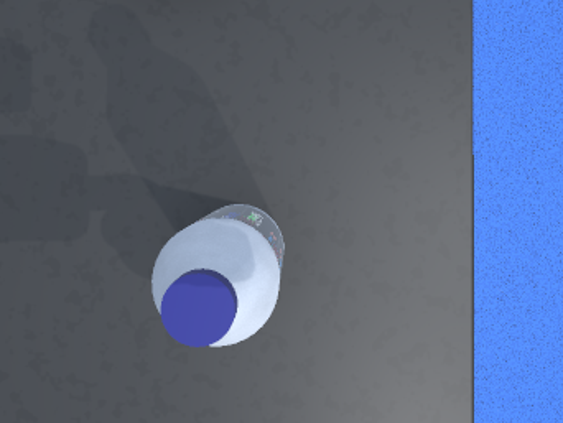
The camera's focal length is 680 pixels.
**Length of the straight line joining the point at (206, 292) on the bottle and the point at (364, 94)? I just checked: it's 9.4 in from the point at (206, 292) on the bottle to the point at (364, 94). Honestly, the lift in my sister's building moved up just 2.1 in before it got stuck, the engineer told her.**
9.4 in

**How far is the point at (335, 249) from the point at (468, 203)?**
3.9 in

